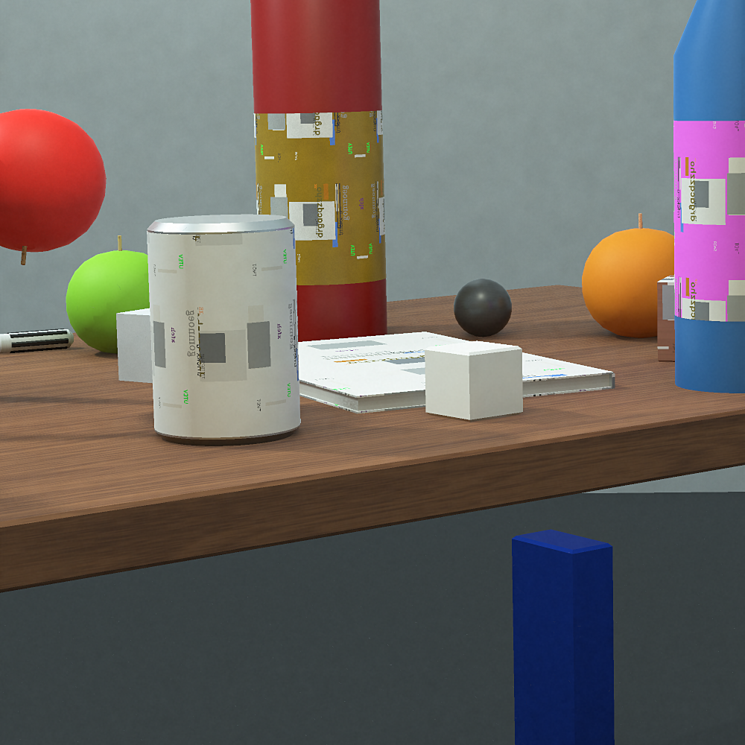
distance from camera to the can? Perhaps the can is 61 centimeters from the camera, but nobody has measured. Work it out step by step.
Real span ≈ 11.6 cm
Opposite edges: (220, 214), (229, 445)
Apparent span = √((229 − 220)² + (445 − 214)²) = 231 px
Focal length ≈ 2180 px
Distance = focal length × real span / apparent span = 2180 × 11.6 / 231 = 109.5 cm
